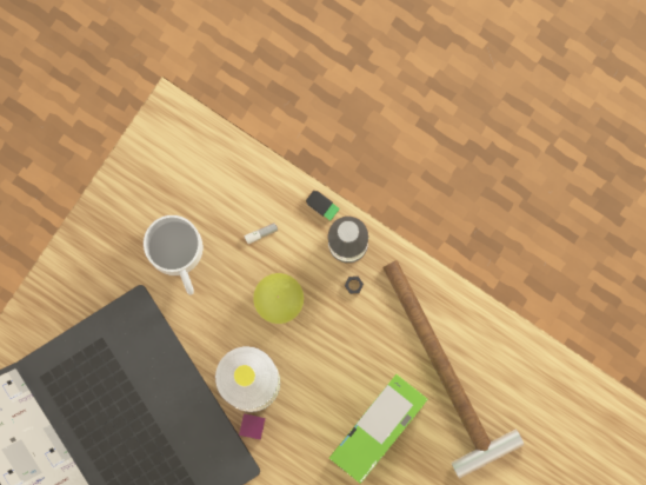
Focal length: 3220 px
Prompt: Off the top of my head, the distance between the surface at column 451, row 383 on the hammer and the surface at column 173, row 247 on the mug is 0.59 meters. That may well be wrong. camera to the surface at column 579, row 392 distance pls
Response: 4.84 meters

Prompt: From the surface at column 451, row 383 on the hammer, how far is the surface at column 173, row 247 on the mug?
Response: 0.47 meters

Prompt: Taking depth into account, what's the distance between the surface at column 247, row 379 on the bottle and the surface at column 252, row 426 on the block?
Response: 0.28 meters

